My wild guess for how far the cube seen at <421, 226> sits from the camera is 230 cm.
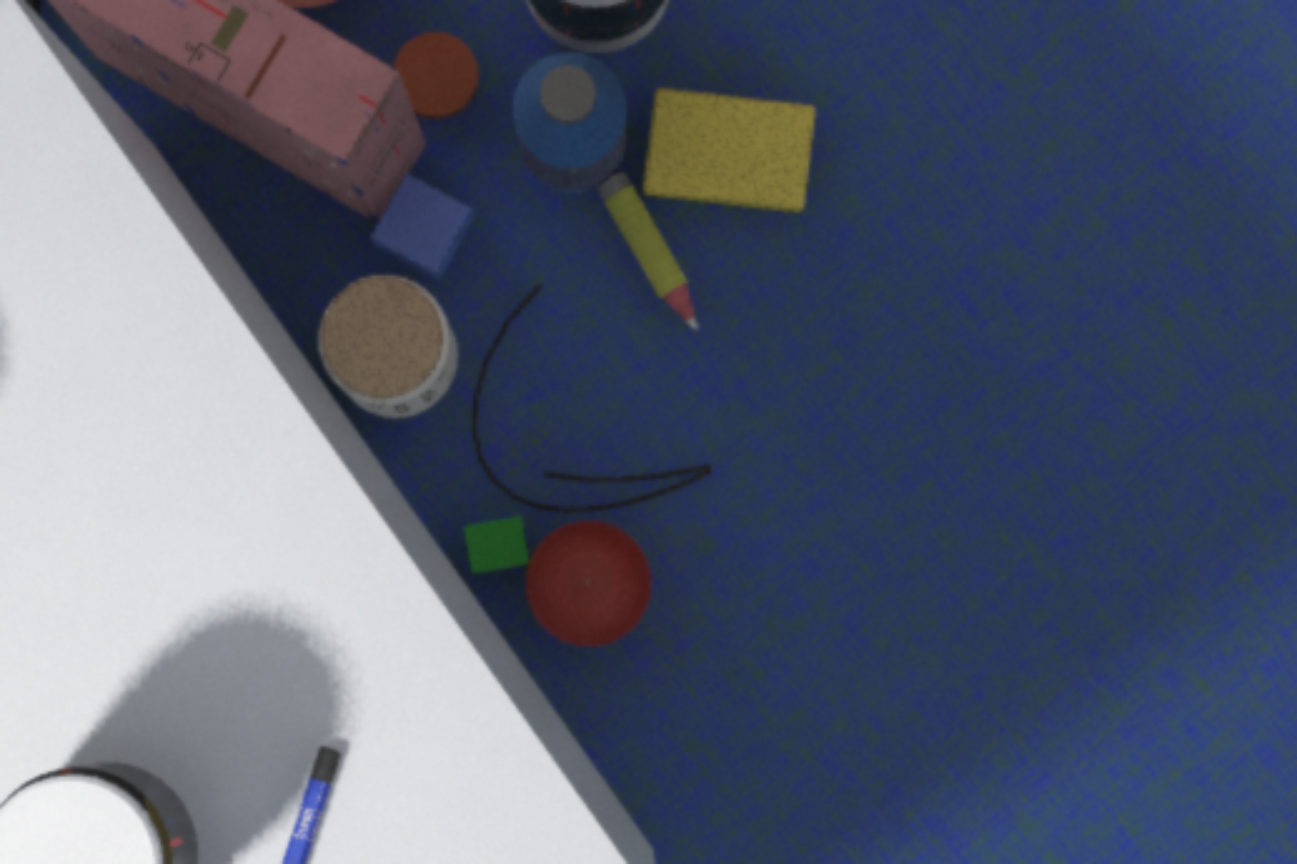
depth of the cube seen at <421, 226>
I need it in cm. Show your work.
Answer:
Real span ≈ 4.5 cm
Edge pixels: (389, 208), (457, 245)
Span in the image = sqrt((457 - 389)^2 + (245 - 208)^2) = 77 px
Focal length ≈ 3820 px
Depth = focal length * real span / span in the image = 3820 * 4.5 / 77 = 223.2 cm
